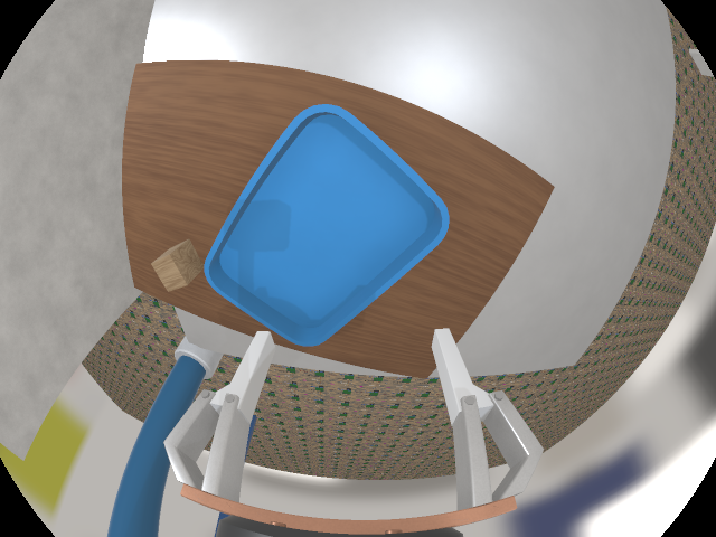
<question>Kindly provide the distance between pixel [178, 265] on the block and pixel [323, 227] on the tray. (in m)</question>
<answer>0.186</answer>
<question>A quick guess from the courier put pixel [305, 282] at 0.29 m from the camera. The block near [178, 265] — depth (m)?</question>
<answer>0.251</answer>
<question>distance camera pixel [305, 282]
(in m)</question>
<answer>0.303</answer>
